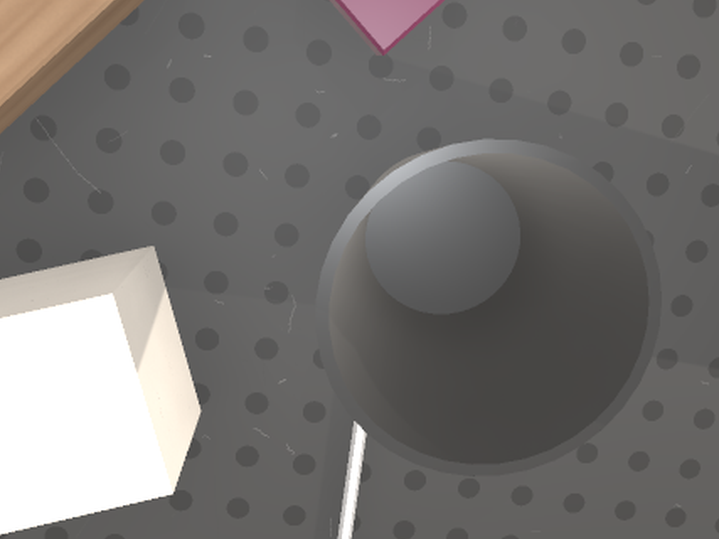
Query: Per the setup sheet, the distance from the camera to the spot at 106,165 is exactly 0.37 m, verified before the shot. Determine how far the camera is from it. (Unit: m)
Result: 0.37
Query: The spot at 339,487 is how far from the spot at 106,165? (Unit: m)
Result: 0.172
